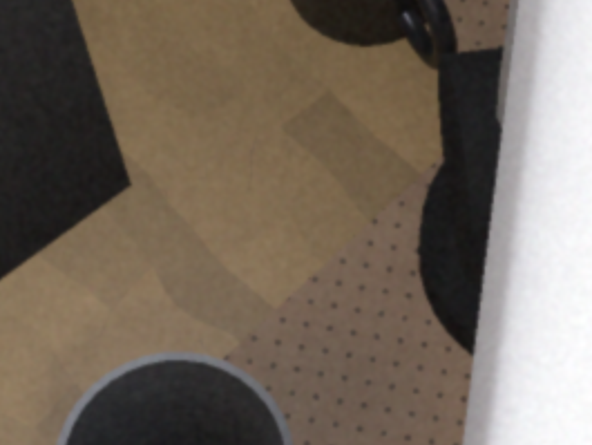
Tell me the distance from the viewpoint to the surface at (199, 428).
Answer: 721 millimetres.
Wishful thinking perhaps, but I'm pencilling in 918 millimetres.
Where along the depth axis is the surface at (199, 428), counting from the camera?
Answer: 721 millimetres.
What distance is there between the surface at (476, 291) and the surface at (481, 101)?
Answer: 125 millimetres.
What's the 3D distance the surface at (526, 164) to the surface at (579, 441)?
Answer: 37 millimetres.
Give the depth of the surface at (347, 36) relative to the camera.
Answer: 815 millimetres.
